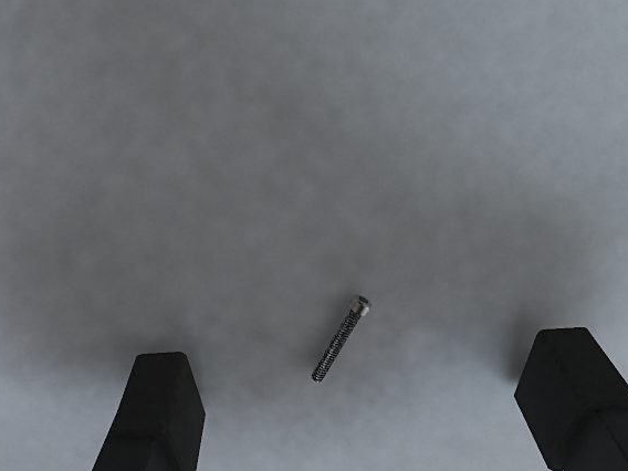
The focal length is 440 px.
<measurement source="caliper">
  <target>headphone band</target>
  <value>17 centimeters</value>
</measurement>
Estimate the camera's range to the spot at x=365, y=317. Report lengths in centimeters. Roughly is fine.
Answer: 10
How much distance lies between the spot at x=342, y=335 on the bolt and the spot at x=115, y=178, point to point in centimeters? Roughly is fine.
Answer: 6
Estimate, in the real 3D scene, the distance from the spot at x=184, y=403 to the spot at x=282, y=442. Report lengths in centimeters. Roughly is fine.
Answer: 4
